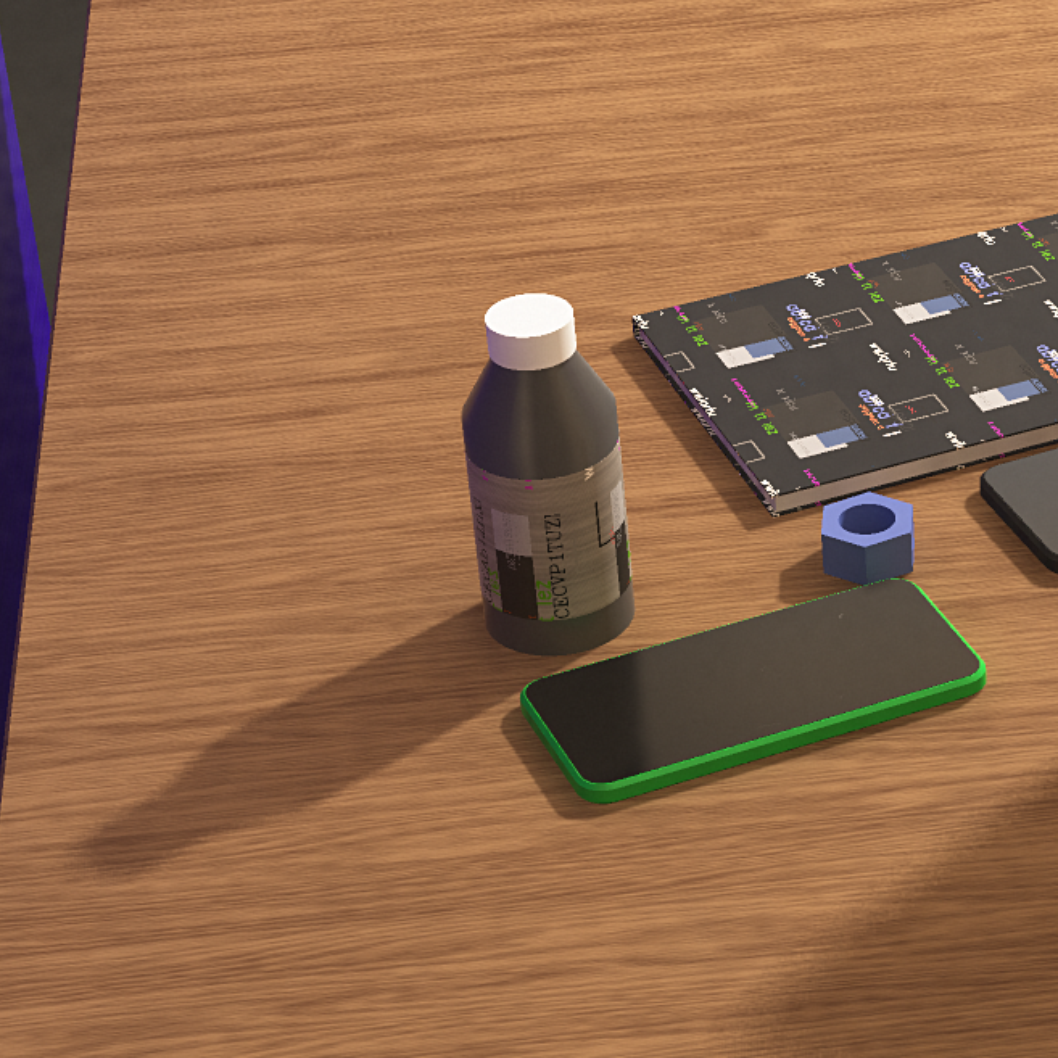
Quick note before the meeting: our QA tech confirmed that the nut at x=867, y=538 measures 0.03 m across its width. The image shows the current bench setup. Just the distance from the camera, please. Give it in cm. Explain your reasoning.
Real span ≈ 3.0 cm (given)
Edges: (822, 538), (913, 538)
Span in the image = 913 - 822 = 91 px
Focal length ≈ 4290 px
Depth = focal length * real span / span in the image = 4290 * 3.0 / 91 = 141.4 cm
